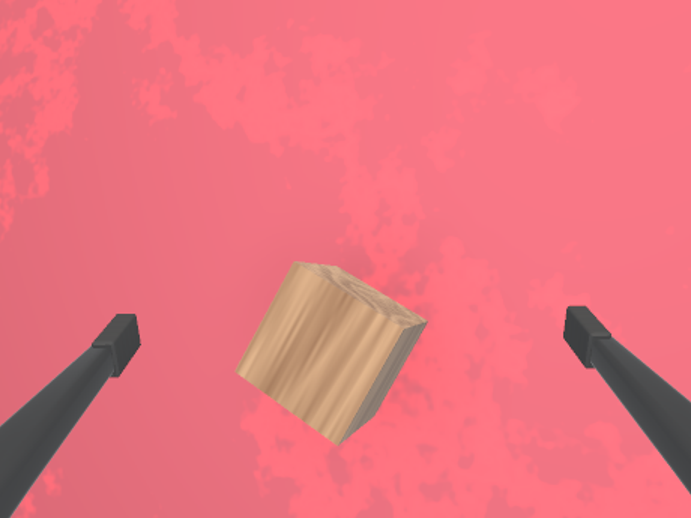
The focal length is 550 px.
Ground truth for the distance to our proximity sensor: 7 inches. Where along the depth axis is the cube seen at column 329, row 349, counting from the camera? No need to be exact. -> 6 inches.
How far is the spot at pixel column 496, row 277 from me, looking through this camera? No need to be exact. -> 7 inches.
